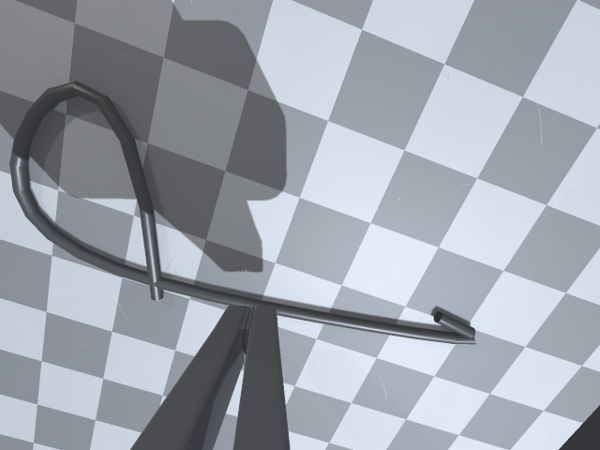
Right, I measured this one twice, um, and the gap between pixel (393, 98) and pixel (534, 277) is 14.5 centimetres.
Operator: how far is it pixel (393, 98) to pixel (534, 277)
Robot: 14.5 centimetres.
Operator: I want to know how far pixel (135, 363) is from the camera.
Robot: 22.4 centimetres.
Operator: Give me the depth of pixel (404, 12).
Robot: 14.9 centimetres.
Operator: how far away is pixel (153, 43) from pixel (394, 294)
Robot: 20 centimetres.
